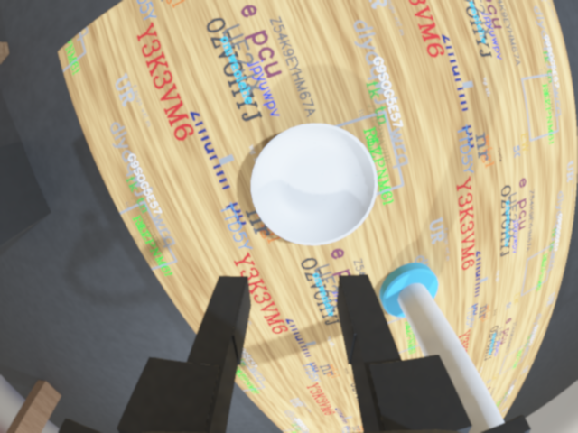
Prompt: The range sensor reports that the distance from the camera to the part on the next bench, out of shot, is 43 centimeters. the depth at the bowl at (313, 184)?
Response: 32 centimeters

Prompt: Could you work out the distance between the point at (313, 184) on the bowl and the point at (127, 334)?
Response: 145.8 centimeters

